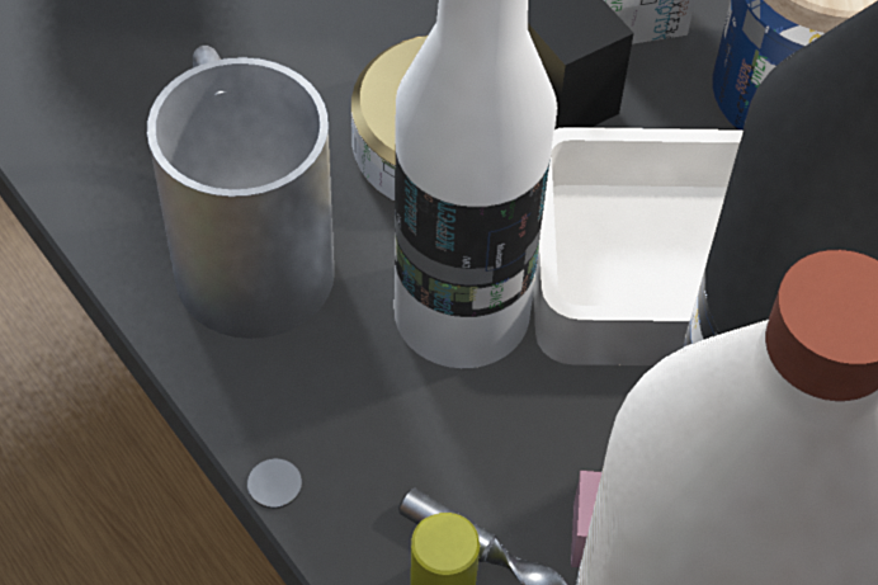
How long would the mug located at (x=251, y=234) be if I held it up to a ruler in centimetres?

12.1 centimeters

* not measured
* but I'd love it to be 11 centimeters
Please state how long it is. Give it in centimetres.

12.1 centimeters

